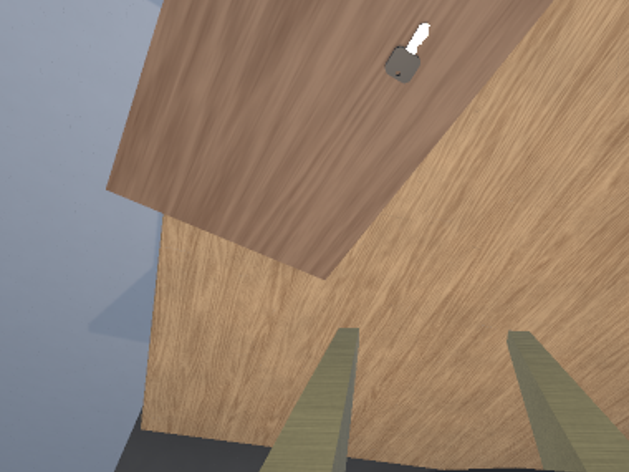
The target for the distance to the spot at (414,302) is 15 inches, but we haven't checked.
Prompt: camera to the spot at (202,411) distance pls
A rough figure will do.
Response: About 26 inches from the camera.

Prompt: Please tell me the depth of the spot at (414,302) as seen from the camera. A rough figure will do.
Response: It's roughly 18 inches from the lens.

